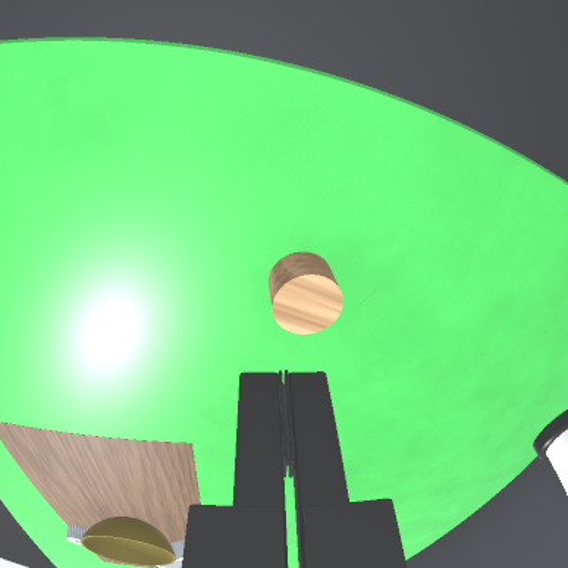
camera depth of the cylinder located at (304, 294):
0.183m
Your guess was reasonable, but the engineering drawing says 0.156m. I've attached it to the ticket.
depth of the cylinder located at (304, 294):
0.156m
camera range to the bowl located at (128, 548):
0.32m
